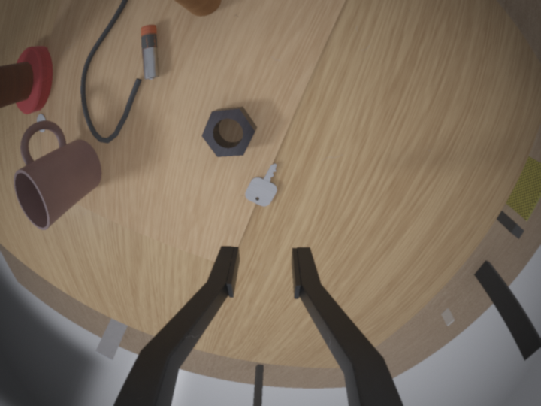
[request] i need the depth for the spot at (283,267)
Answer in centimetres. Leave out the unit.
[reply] 27
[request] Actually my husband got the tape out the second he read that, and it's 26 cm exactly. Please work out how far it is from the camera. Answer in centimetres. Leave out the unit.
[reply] 26
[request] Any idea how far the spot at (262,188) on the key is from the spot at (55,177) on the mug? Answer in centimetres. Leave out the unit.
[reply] 20
